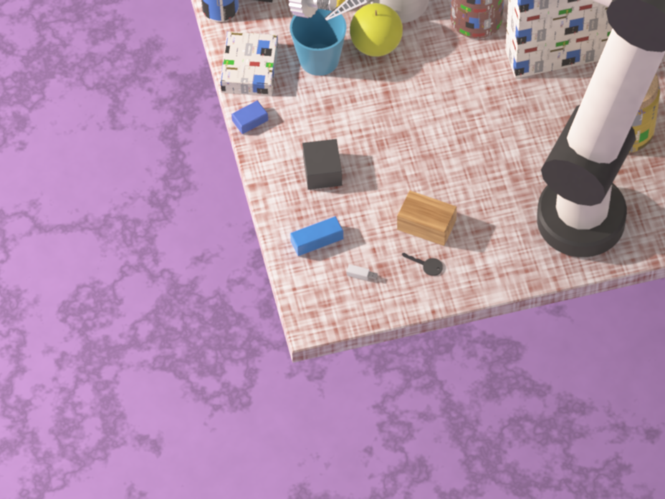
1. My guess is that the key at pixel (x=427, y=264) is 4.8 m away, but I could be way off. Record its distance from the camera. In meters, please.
roughly 3.58 m
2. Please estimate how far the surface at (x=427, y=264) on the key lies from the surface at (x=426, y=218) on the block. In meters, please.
roughly 0.06 m
